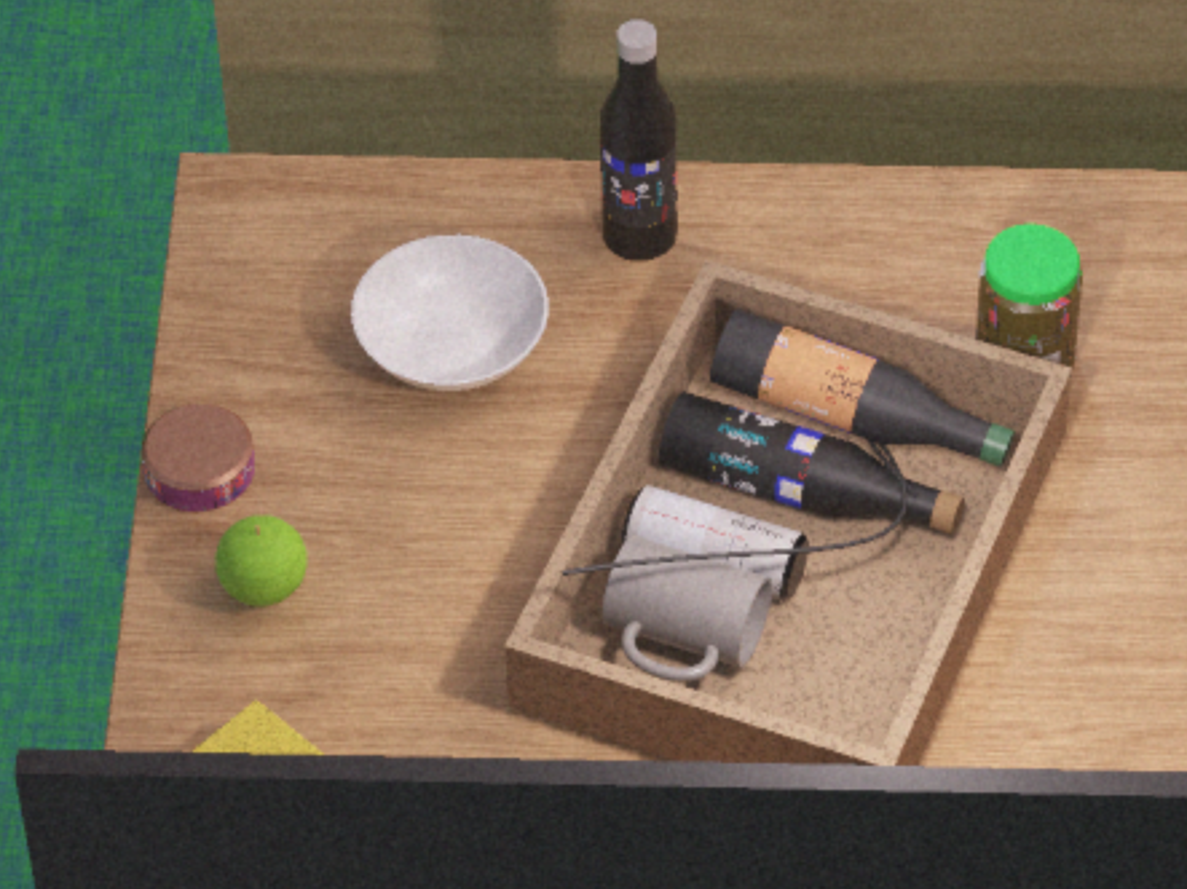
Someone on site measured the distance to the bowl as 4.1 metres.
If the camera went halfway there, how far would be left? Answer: 2.05 metres.
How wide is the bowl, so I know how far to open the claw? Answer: 0.16 metres.
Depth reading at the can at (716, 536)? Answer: 3.88 metres.
